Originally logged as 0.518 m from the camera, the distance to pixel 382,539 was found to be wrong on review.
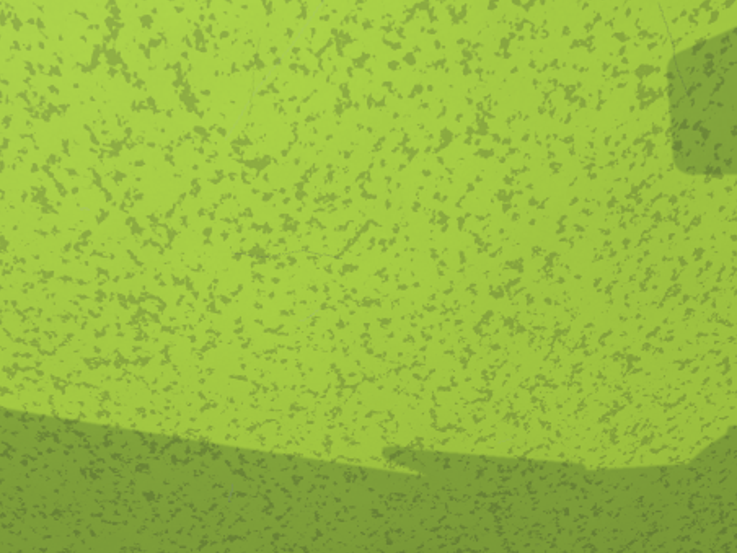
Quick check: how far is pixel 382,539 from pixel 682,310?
0.108 m
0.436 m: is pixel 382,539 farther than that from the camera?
nope
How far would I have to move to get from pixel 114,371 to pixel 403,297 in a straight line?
0.074 m
